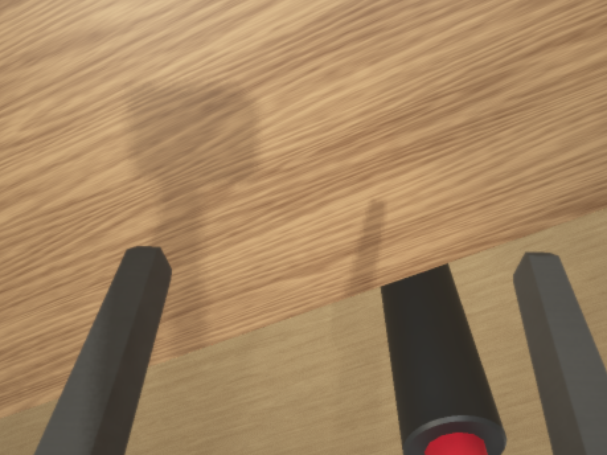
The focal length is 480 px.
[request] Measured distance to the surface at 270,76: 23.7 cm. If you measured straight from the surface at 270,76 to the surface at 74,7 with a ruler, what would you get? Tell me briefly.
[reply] Straight line: 9.1 cm.
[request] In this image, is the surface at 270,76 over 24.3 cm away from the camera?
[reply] No
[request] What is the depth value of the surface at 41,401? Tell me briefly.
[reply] The depth is 38.6 cm.
